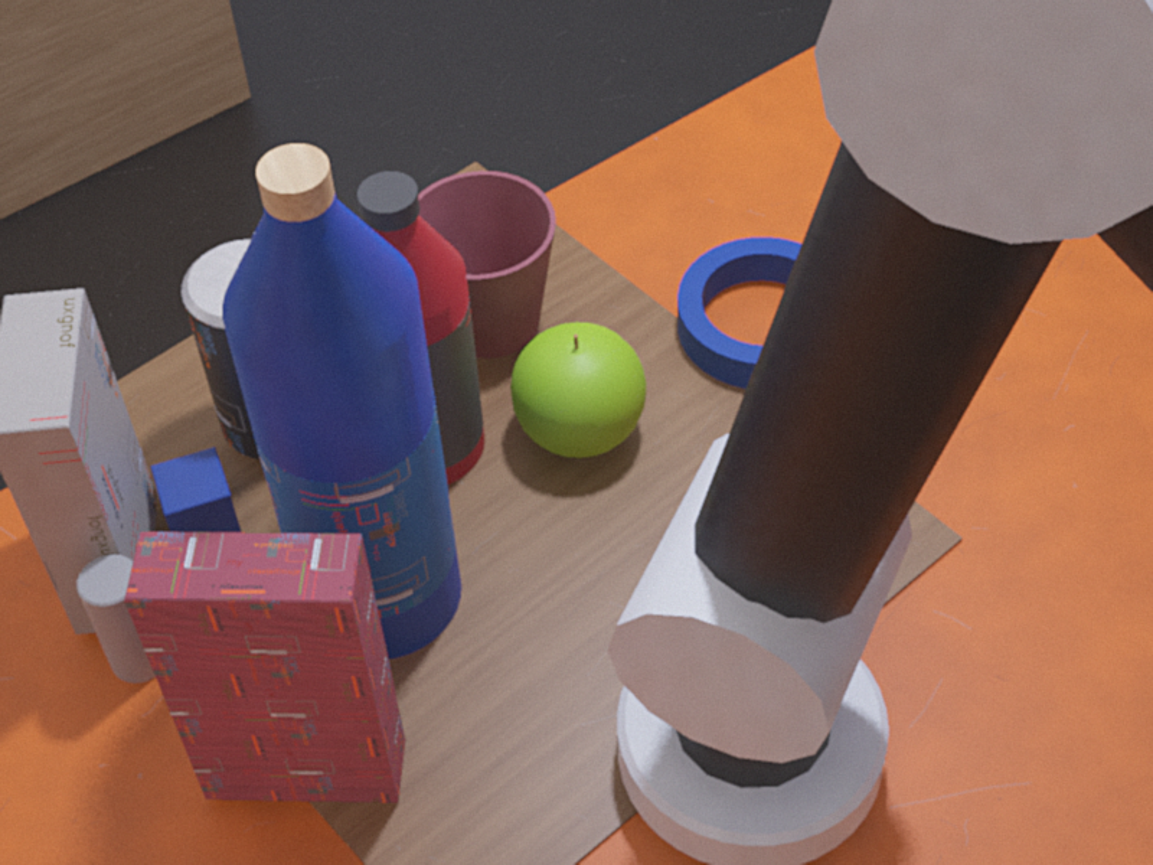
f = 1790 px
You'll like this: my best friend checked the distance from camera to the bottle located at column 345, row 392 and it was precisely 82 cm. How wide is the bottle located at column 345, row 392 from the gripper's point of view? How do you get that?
Distance = 82.0 cm (as stated)
Edges: (252, 425), (430, 377)
Size in pixels = √((430 − 252)² + (425 − 377)²) = 184 px
Physical size = distance × size in pixels / focal length = 82.0 × 184 / 1790 = 8.4 cm
